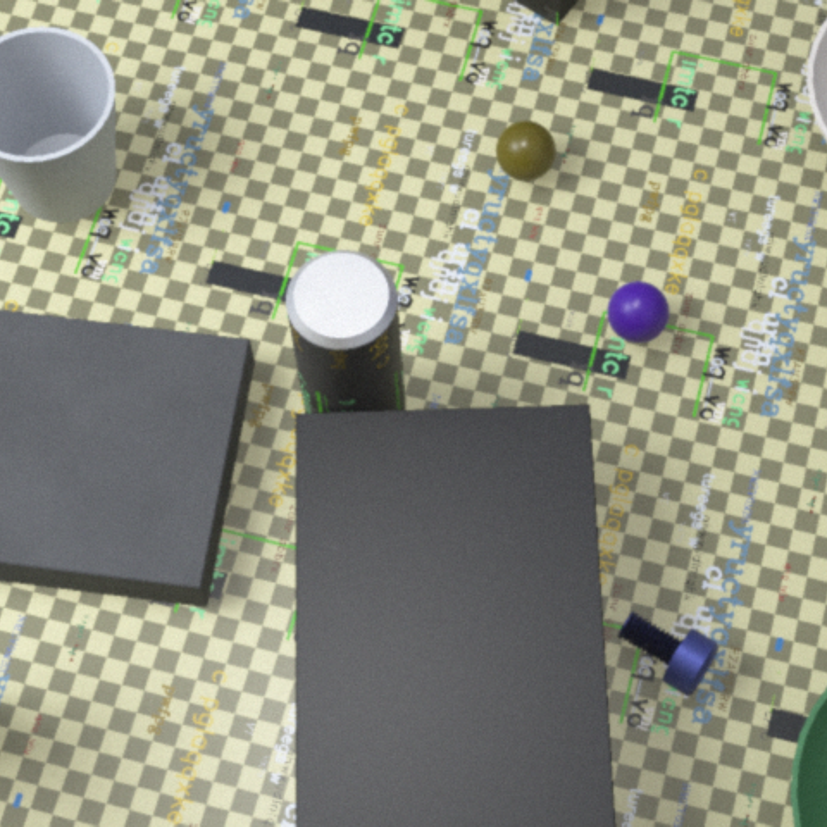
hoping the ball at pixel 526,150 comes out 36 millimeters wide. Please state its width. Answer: 32 millimeters
